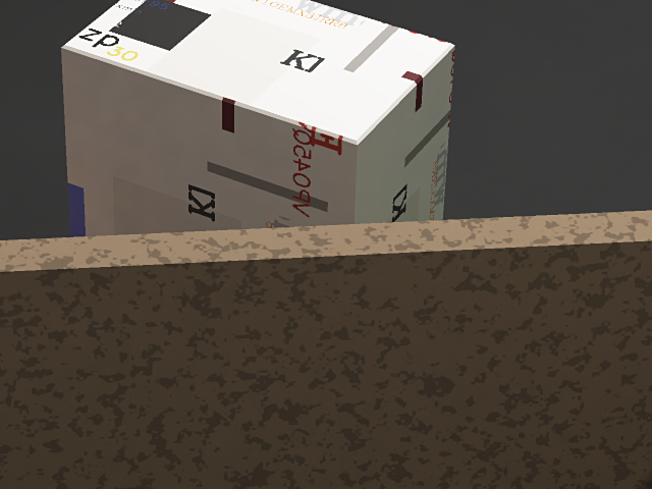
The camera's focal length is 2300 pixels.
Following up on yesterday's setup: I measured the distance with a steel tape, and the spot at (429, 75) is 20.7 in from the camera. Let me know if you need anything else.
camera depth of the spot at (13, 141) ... 29.7 in
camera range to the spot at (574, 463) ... 17.5 in
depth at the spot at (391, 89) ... 20.4 in
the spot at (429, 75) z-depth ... 20.7 in
